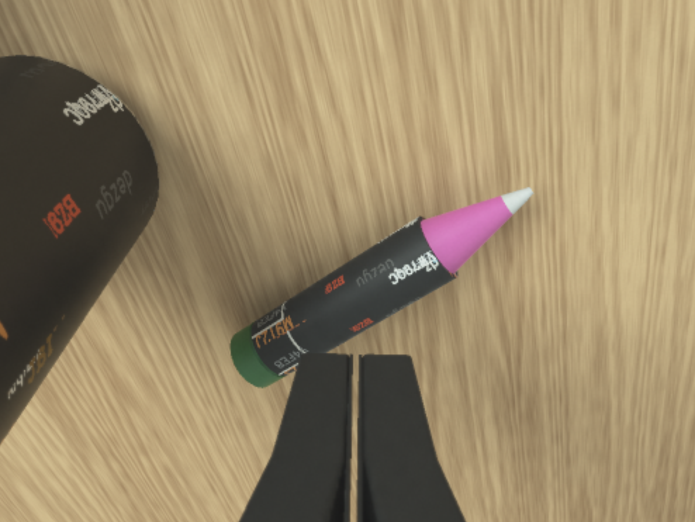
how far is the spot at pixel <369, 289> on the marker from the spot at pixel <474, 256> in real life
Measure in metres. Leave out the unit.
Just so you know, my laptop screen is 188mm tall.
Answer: 0.034
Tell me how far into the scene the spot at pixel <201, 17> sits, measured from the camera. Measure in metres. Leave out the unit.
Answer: 0.131
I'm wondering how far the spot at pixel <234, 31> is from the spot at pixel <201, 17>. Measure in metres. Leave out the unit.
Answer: 0.008
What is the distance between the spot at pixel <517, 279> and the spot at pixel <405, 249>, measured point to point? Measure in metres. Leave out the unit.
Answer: 0.041
